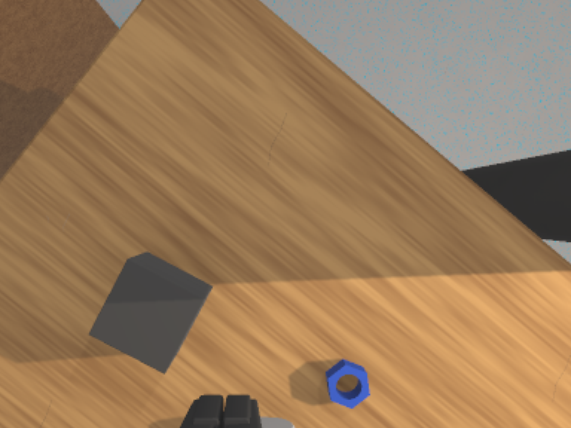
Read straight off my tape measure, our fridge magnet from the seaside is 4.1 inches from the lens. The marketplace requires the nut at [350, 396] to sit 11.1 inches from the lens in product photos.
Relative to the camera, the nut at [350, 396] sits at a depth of 9.8 inches.
